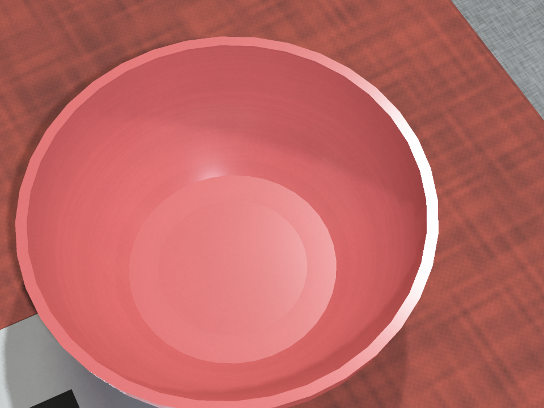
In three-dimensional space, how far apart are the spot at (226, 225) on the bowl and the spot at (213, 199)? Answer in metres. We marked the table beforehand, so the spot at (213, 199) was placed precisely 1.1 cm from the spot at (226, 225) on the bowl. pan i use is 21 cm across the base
0.011
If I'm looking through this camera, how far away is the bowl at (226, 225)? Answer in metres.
0.458
